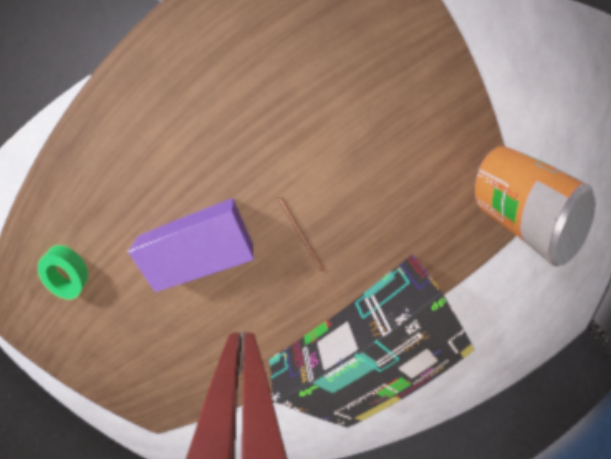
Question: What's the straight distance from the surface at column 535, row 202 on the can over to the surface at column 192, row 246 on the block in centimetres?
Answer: 27.1 centimetres.

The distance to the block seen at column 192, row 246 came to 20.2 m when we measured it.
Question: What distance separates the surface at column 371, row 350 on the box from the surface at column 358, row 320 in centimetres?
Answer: 3.5 centimetres.

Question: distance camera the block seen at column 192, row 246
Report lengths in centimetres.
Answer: I think there's been a mix-up: it looks like 20.2 centimetres, not 20.2 m.

